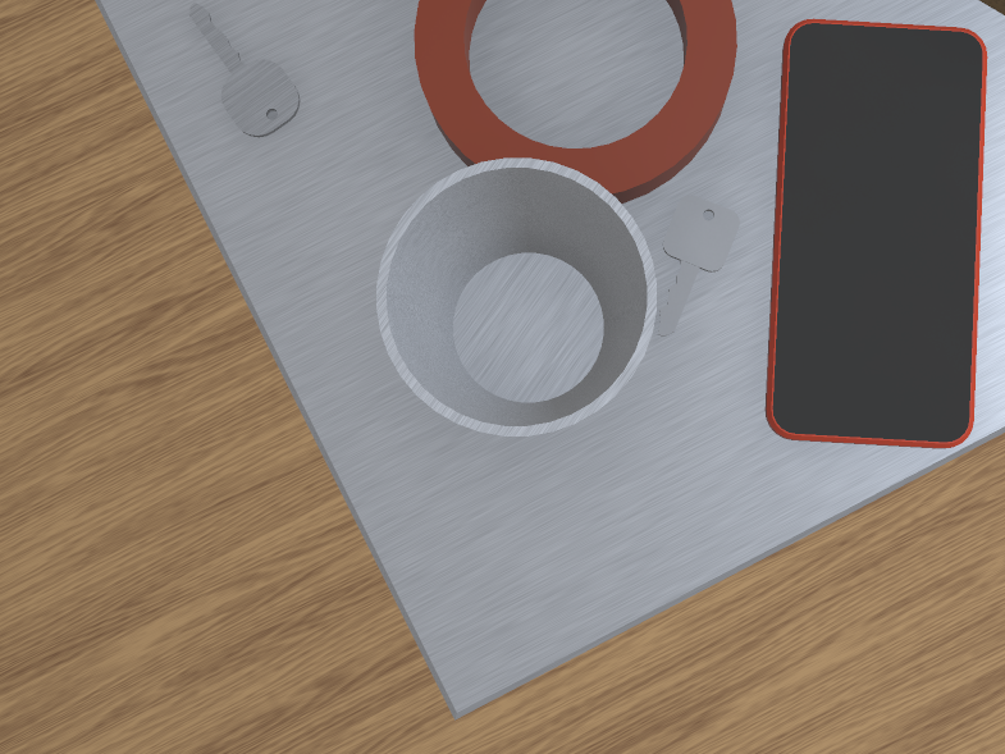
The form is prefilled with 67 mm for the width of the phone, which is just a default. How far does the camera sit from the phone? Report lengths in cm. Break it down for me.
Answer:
Physical size ≈ 7.1 cm
Opposite edges: (773, 228), (979, 238)
Size in pixels = √((979 - 773)² + (238 - 228)²) = 206 px
Focal length ≈ 1730 px
Distance = focal length × physical size / size in pixels = 1730 × 7.1 / 206 = 59.6 cm
